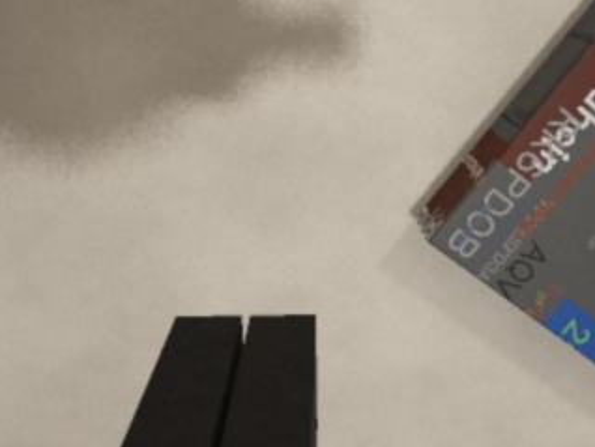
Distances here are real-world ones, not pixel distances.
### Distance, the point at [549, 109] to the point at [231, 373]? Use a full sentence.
The Euclidean distance from the point at [549, 109] to the point at [231, 373] measures 0.149 metres.

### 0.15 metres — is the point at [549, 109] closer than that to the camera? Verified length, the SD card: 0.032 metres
No.

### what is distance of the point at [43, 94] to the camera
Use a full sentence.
The point at [43, 94] is at a depth of 0.219 metres.

